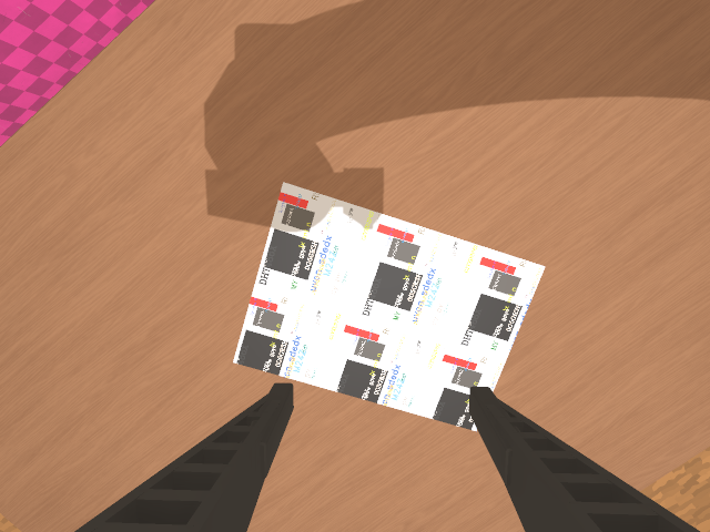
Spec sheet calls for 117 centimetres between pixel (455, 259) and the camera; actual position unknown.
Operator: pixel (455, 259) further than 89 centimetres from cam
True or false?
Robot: false
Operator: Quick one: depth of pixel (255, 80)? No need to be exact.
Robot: roughly 38 centimetres
